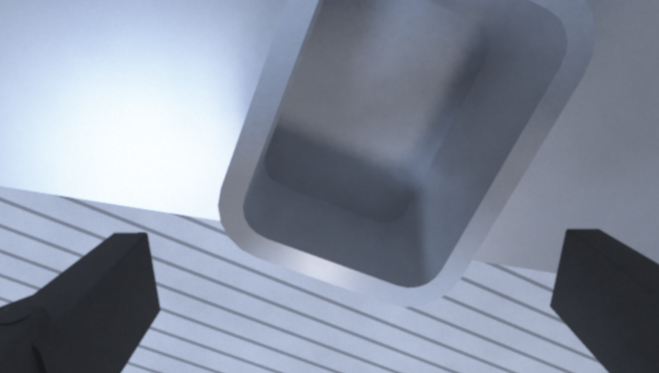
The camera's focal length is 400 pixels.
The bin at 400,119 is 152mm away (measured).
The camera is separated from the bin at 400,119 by 152mm.
